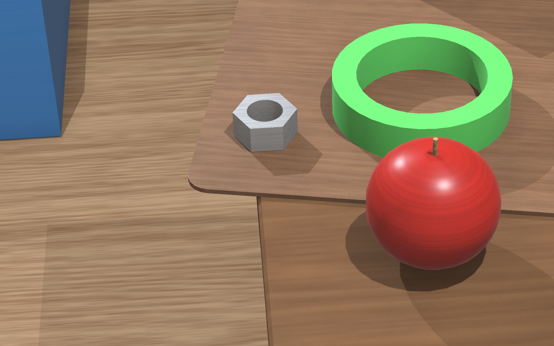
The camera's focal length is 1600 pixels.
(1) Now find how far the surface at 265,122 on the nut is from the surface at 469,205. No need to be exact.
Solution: 0.16 m
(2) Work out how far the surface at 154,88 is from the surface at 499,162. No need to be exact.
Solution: 1.52 m
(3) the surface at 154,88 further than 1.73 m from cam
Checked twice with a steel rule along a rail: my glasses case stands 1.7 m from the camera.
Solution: yes
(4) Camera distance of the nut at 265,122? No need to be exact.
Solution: 0.9 m
